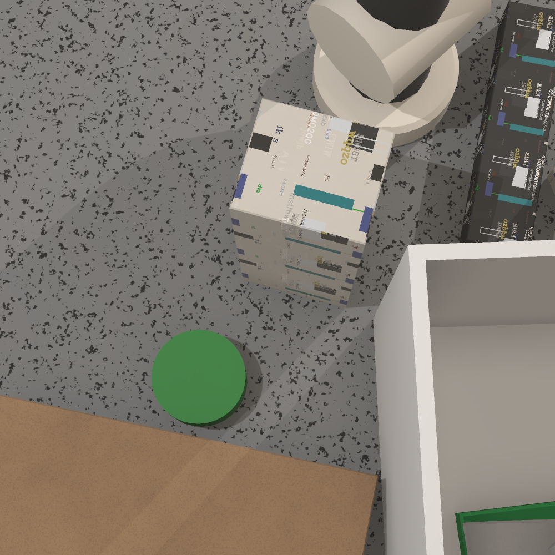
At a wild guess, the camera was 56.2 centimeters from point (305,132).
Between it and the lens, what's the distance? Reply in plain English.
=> The depth of point (305,132) is 57.8 centimeters.
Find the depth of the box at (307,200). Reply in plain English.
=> The range from the camera to the box at (307,200) is 57 centimeters.
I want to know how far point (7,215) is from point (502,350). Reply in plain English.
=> Straight-line distance, point (7,215) to point (502,350): 36.4 centimeters.
